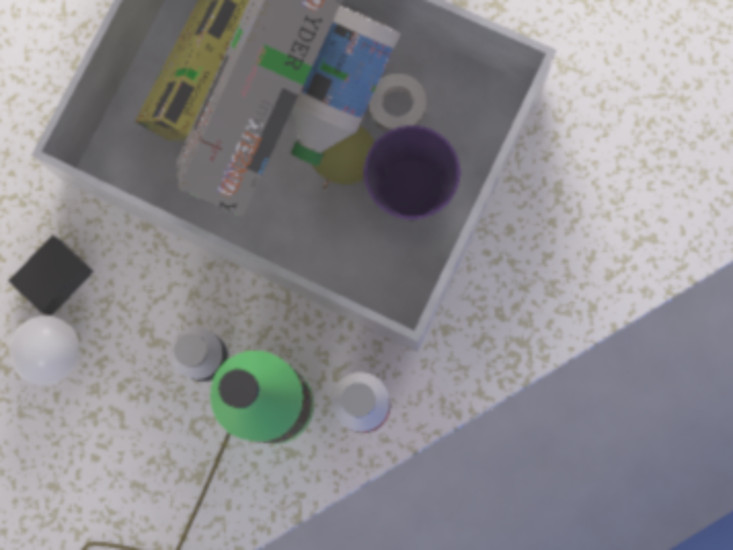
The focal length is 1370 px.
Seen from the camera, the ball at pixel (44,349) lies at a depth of 1299 millimeters.
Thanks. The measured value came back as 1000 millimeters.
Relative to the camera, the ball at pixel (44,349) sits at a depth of 1000 millimeters.
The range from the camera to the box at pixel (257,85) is 879 millimeters.
